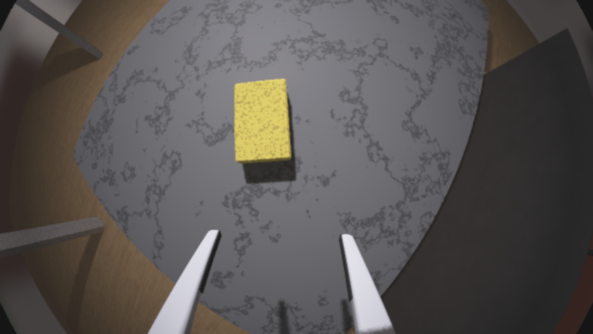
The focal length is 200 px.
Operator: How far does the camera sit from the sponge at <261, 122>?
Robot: The camera is separated from the sponge at <261, 122> by 23.2 cm.
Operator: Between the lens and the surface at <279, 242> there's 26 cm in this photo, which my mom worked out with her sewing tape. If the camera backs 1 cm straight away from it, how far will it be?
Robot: That would be 27 cm.
